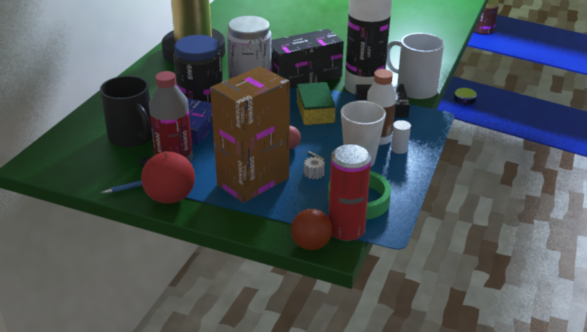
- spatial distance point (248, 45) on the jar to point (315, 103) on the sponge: 160 mm.
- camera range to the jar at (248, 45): 1280 mm.
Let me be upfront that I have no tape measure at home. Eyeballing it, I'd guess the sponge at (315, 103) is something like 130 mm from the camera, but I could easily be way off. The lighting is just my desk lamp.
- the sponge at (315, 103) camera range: 1261 mm.
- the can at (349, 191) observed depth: 966 mm.
